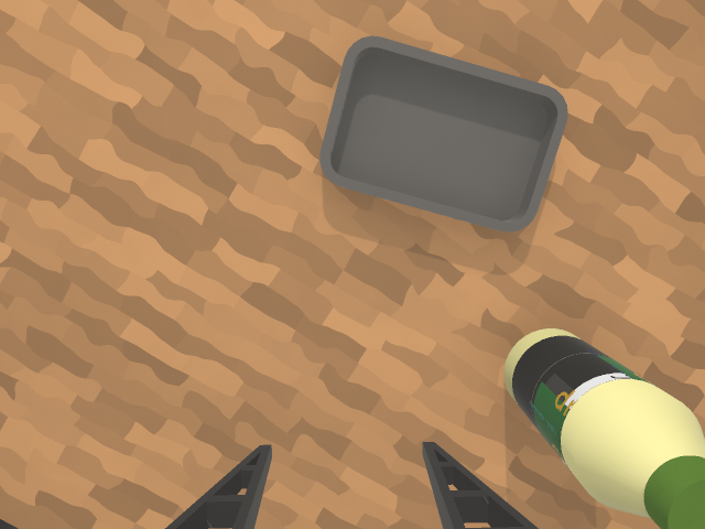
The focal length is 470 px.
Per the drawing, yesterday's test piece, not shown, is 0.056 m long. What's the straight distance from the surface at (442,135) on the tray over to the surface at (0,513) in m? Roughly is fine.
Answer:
0.36
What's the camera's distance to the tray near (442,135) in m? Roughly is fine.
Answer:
0.26
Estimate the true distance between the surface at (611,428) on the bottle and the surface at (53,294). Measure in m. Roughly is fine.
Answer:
0.3
